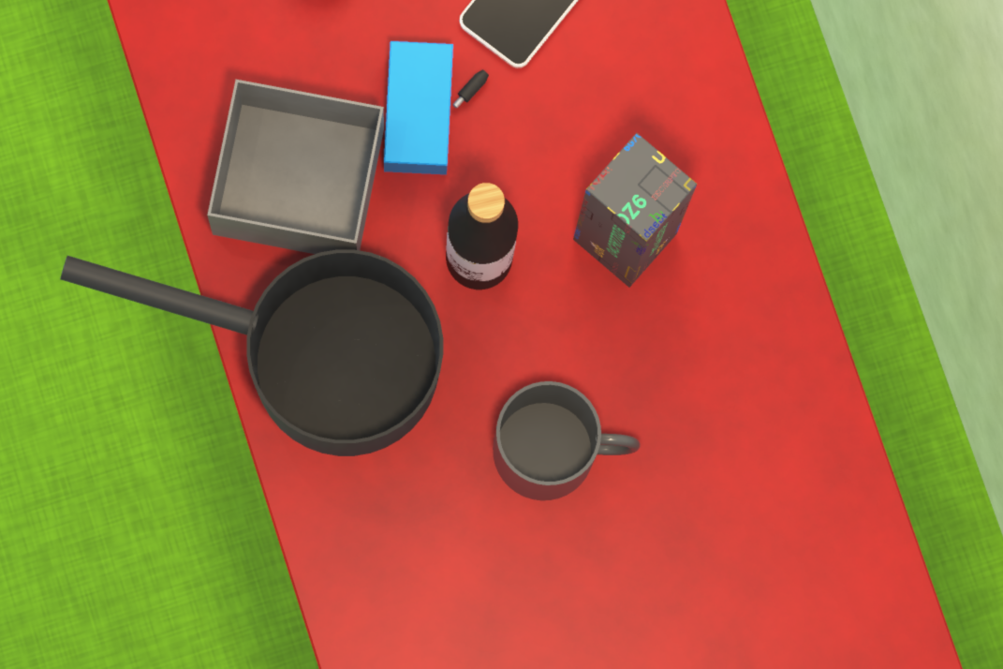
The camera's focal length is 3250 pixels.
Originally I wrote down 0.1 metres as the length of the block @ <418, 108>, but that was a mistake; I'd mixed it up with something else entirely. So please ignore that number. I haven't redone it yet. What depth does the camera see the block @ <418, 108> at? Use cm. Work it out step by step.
Real span ~ 11.9 cm
Edge pixels: (415, 173), (421, 42)
Span in pixels = sqrt((421 - 415)**2 + (173 - 42)**2) = 131 px
Distance = focal length * real span / span in pixels = 3250 * 11.9 / 131 = 295.2 cm
